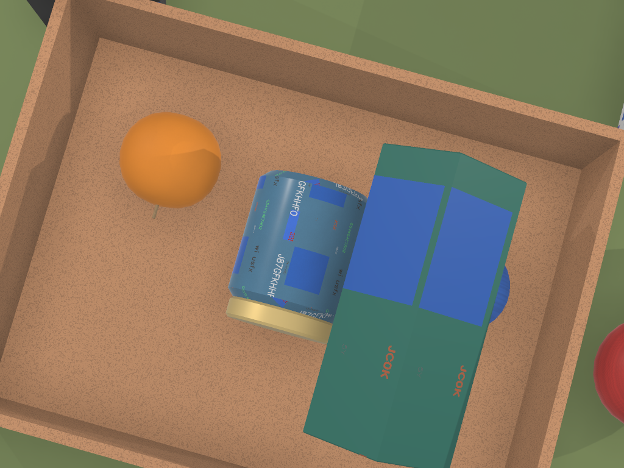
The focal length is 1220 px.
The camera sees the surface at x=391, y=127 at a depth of 93.5 cm.
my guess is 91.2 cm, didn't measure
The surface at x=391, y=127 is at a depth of 93.5 cm.
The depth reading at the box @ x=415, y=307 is 77.4 cm.
